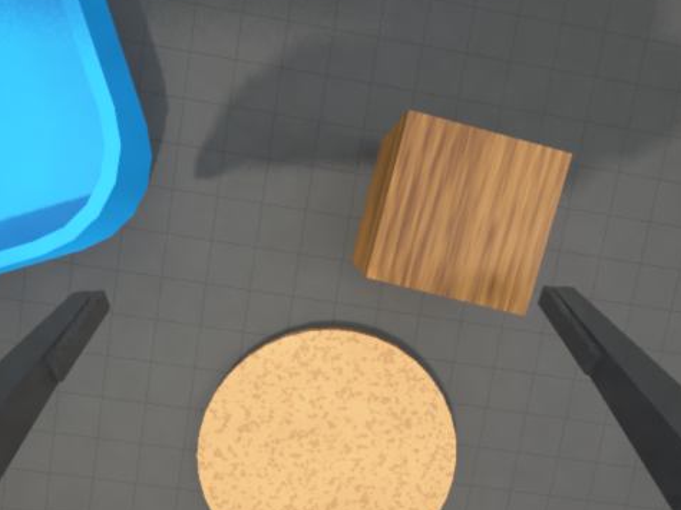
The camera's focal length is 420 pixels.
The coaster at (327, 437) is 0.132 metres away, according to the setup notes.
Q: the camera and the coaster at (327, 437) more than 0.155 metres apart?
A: no
